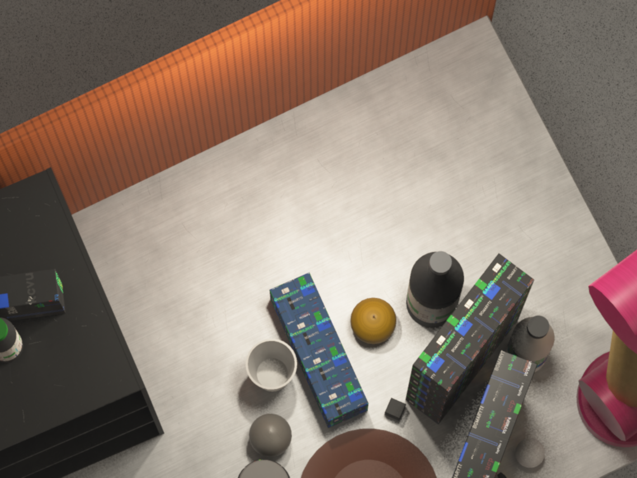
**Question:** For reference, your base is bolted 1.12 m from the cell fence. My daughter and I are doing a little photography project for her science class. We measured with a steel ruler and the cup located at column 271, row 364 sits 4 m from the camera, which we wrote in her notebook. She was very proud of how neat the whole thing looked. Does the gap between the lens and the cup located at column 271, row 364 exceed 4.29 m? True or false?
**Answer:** false

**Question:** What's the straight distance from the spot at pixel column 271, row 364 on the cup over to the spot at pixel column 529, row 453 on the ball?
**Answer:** 0.4 m

